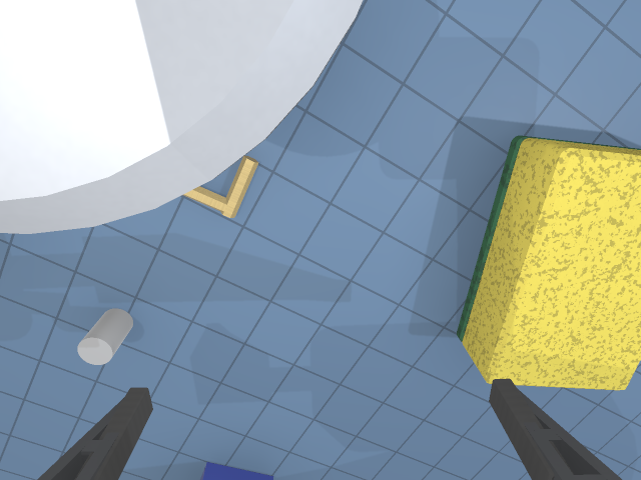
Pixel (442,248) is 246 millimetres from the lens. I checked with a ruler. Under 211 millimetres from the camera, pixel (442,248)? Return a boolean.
False
